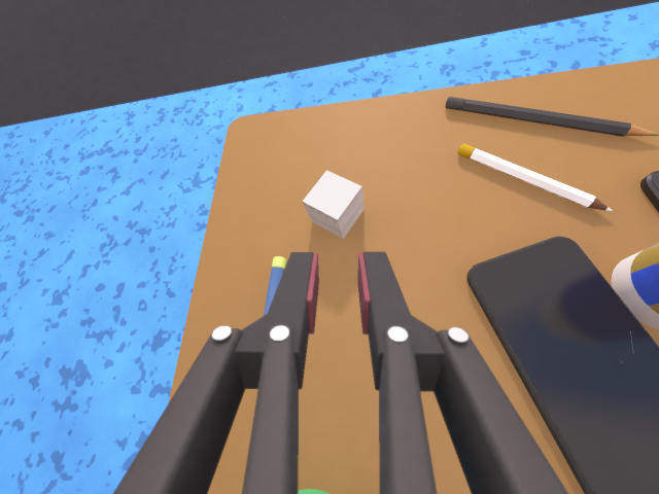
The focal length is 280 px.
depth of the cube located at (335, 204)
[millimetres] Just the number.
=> 192
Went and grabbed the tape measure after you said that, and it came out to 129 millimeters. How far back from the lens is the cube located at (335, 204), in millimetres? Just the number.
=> 129
